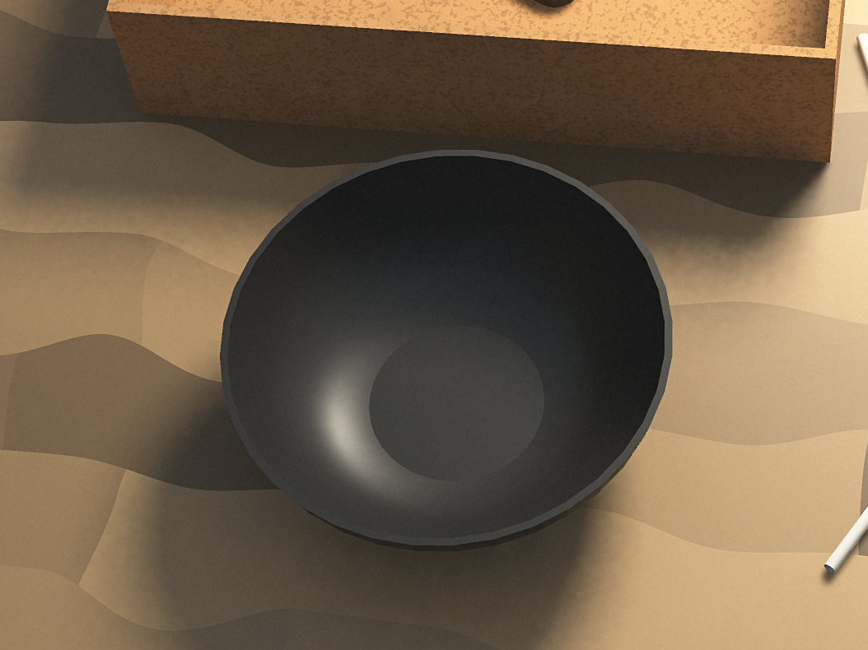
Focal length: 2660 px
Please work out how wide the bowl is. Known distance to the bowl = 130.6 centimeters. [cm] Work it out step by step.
Distance ≈ 130.6 cm, as given
Edges: (220, 350), (671, 350)
Apparent size = 671 − 220 = 451 px
Physical size = distance × apparent size ÷ focal length = 130.6 × 451 ÷ 2660 = 22.1 cm
